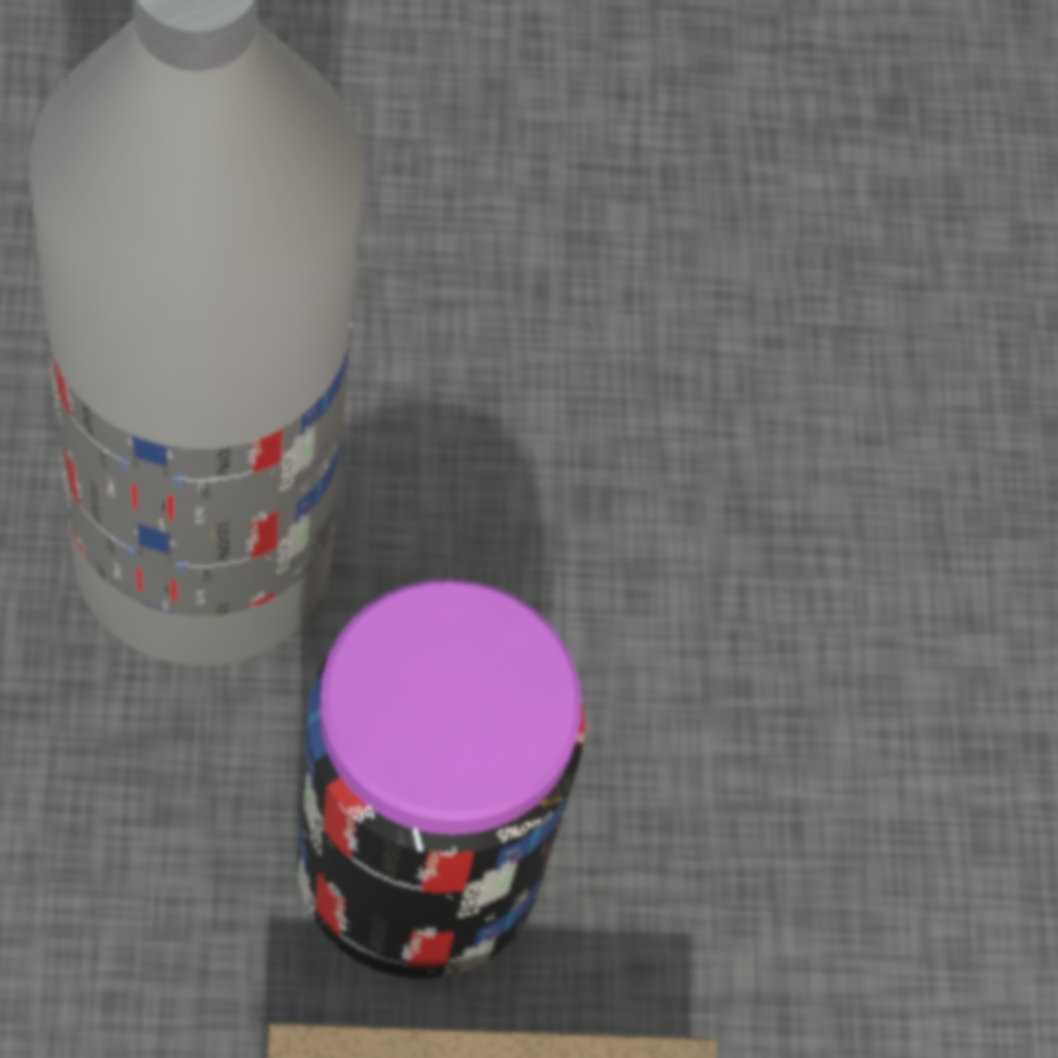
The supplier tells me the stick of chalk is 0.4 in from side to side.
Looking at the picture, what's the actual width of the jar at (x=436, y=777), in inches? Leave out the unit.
3

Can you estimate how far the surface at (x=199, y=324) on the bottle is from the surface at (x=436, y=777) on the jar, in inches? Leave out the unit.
5.5

